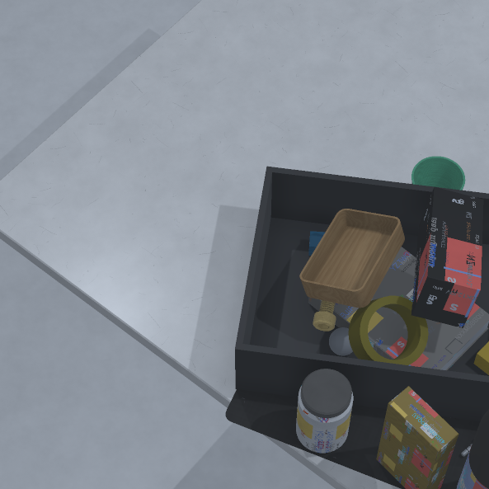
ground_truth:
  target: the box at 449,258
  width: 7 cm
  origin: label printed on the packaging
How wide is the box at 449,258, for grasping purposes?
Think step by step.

Physical span = 7.0 cm (given)
Answer: 7.0 cm
